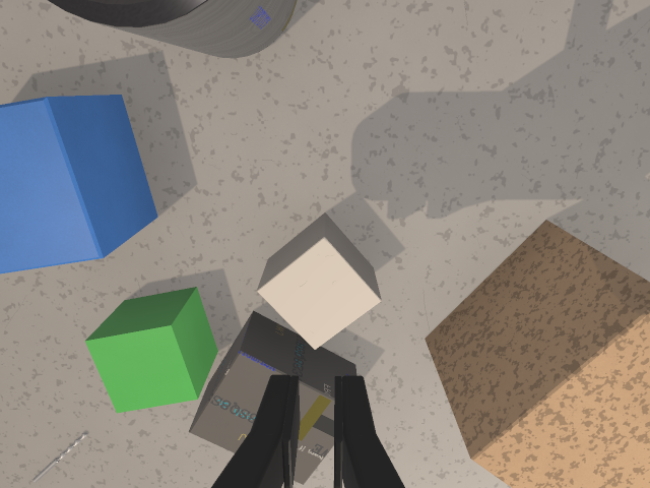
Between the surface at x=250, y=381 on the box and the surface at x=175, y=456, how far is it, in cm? 12 centimeters
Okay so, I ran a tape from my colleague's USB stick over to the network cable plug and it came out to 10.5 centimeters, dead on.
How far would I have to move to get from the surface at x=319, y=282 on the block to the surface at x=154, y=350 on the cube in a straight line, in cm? 8.9 centimeters
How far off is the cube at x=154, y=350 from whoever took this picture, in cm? 21.8 centimeters
